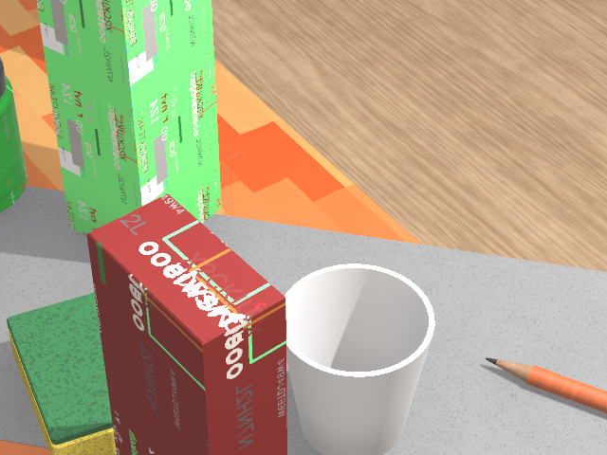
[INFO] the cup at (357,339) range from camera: 781mm.
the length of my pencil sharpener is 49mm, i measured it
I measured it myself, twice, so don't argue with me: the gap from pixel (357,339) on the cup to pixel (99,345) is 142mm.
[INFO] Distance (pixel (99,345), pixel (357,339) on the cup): 142mm.
